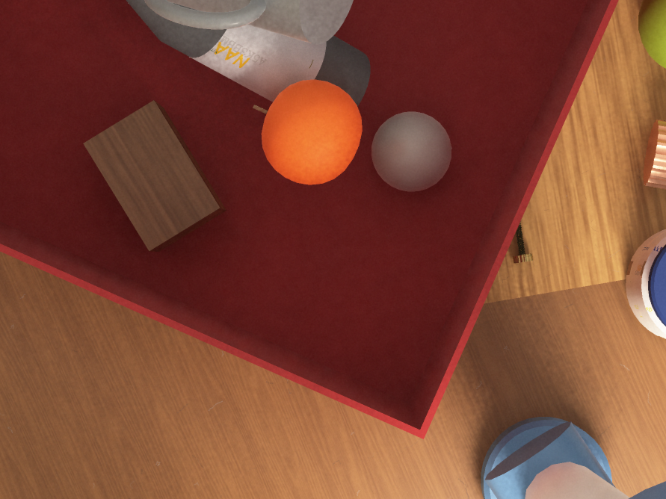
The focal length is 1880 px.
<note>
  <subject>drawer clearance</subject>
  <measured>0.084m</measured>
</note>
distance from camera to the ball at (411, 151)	1.3m
